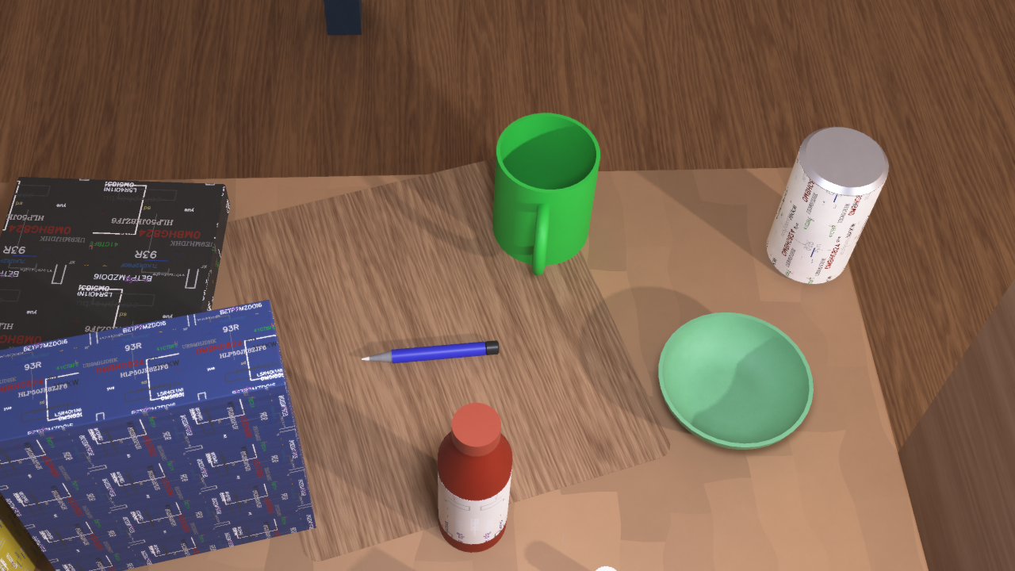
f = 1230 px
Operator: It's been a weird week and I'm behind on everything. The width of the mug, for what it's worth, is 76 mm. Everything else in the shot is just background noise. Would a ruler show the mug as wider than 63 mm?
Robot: Yes.
